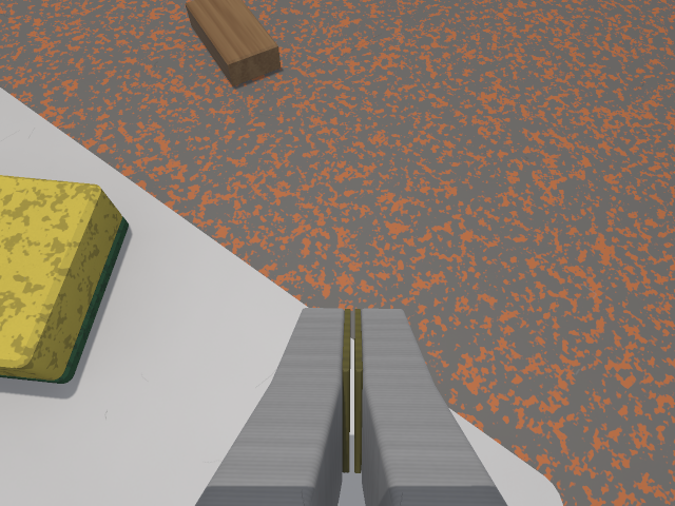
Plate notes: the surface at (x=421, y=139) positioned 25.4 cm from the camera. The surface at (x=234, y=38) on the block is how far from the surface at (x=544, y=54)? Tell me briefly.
It comes to 20.3 cm.
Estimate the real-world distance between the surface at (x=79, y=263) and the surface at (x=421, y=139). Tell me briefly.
It comes to 18.6 cm.
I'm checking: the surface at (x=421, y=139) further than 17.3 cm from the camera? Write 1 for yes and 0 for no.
1
